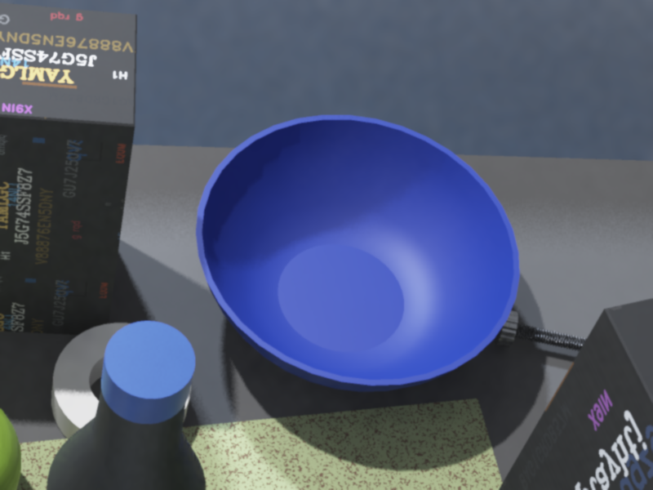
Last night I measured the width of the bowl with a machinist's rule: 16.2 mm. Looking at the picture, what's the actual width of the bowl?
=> About 16.2 centimetres, going by the photo. Is 16.2 mm a typo?
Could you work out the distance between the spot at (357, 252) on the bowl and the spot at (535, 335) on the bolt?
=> 10.4 centimetres.
